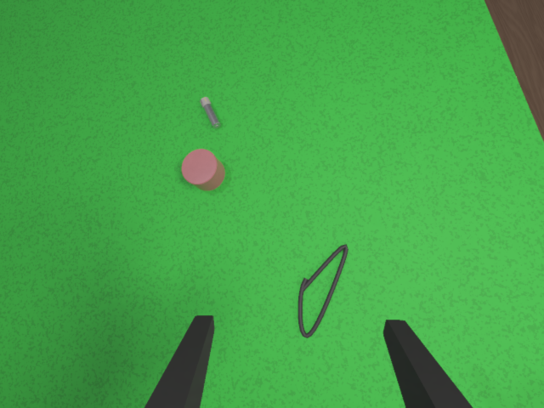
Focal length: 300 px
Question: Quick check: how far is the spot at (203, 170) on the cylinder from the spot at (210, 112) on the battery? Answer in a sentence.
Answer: Taking depth into account, the spot at (203, 170) on the cylinder and the spot at (210, 112) on the battery are 101 millimetres apart.

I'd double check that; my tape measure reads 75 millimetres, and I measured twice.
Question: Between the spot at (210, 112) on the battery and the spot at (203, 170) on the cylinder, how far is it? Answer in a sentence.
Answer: The 3D distance between the spot at (203, 170) on the cylinder and the spot at (210, 112) on the battery comes to 75 millimetres.

